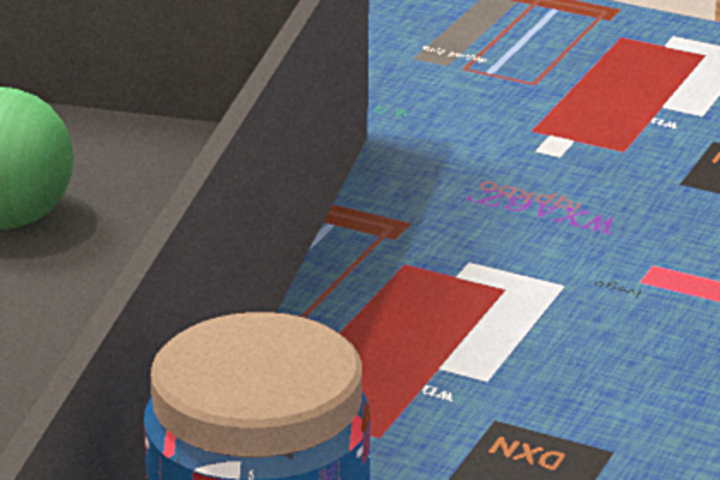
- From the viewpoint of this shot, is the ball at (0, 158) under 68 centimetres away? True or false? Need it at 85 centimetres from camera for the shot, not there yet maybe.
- False.
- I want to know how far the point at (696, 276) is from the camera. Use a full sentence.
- The z-distance from the camera to the point at (696, 276) is 107.5 centimetres.
